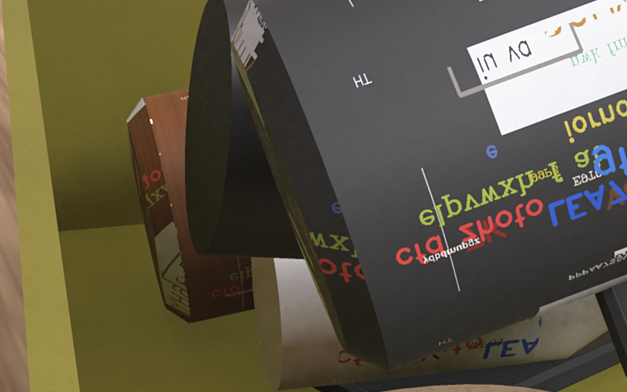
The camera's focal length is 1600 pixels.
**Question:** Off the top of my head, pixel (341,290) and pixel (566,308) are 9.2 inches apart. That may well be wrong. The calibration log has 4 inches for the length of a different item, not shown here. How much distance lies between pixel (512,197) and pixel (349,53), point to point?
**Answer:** Somewhere around 1.4 inches.

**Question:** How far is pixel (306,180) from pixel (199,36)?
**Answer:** Roughly 4.8 inches in a straight line.

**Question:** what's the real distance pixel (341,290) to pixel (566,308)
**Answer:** 6.3 inches or so.

